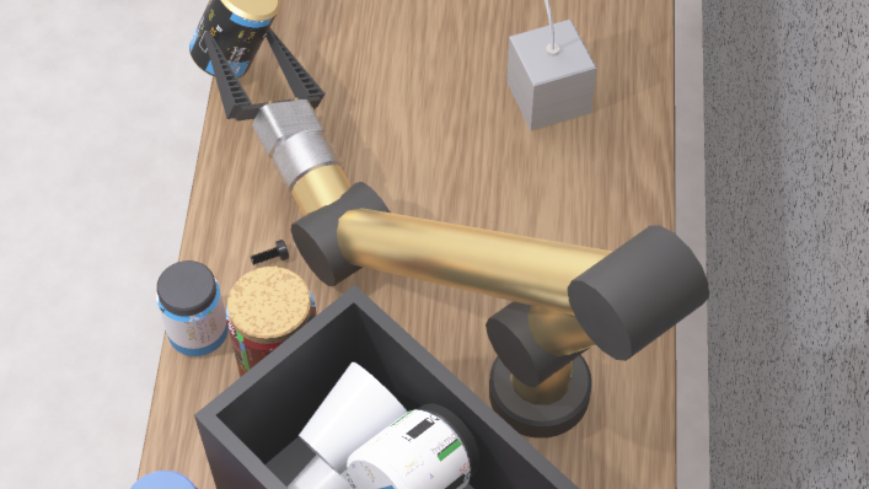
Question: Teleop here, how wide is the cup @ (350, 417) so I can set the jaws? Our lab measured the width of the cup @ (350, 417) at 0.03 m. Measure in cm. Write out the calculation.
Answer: Physical size = 3.0 cm (your figure)
So the width is 3.0 cm.
